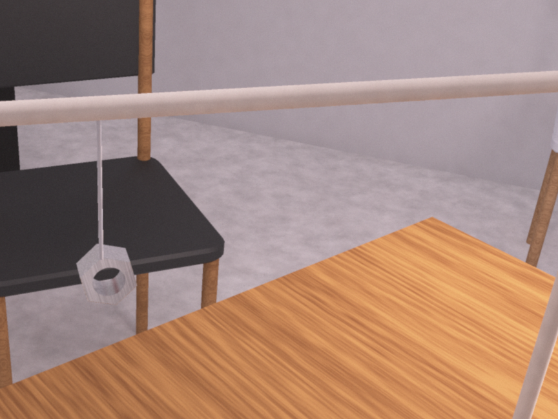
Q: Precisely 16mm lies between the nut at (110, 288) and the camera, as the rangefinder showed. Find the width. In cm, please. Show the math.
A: 16mm can't be right, so I'll go by the picture.
Depth ≈ 41.1 cm
Opposite edges: (81, 282), (131, 266)
Size in the image = sqrt((131 - 81)^2 + (282 - 266)^2) = 52 px
Focal length ≈ 840 px
Physical size = depth * size in the image / focal length = 41.1 * 52 / 840 = 2.5 cm
